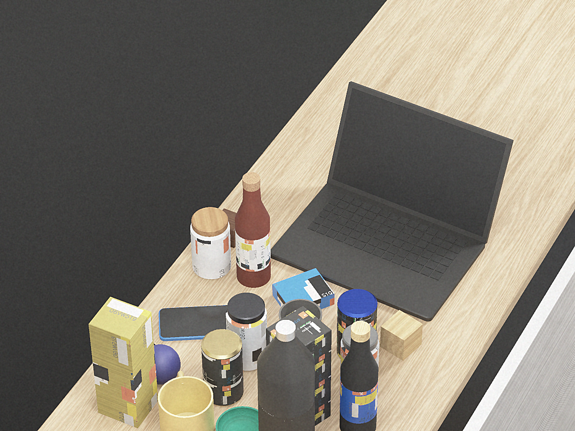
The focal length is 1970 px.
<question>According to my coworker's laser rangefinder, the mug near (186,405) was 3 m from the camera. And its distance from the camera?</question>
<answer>3 m</answer>
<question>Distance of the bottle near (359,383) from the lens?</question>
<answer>2.89 m</answer>
